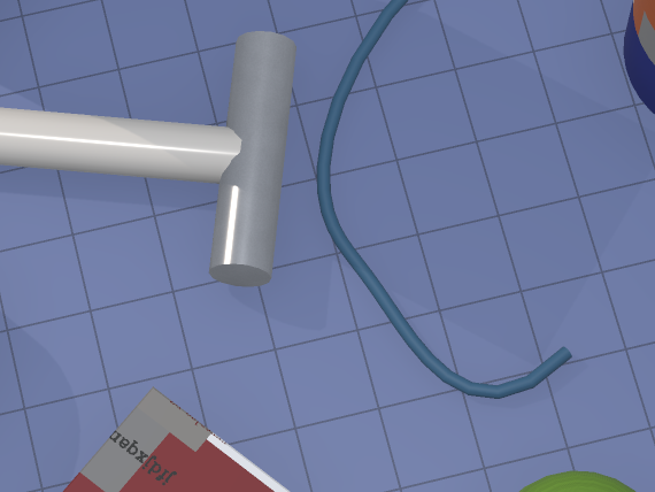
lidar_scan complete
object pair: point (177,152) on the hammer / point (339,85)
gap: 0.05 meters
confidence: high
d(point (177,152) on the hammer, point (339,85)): 0.05 meters
